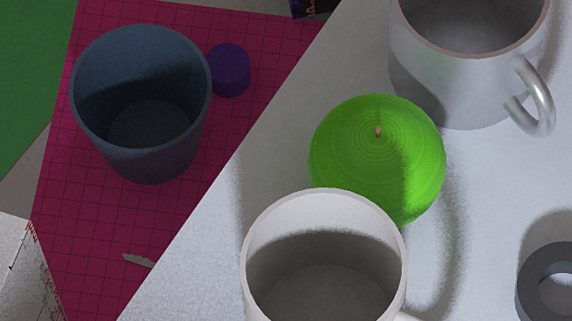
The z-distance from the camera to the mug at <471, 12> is 1212 mm.
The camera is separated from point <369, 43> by 1211 mm.
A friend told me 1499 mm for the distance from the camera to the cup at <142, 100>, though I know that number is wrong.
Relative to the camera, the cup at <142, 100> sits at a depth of 1363 mm.
